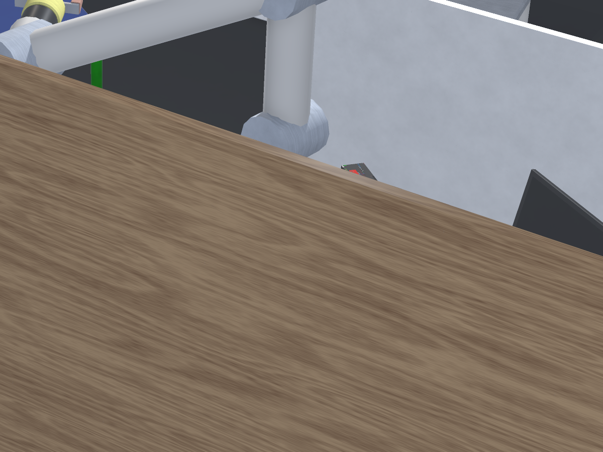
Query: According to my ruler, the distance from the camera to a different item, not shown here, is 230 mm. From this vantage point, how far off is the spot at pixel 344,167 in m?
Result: That's 3.1 meters.
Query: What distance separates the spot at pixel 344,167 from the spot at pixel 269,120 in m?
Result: 0.3 meters or so.
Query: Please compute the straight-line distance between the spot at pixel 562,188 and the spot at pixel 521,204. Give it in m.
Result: Close to 0.47 meters.
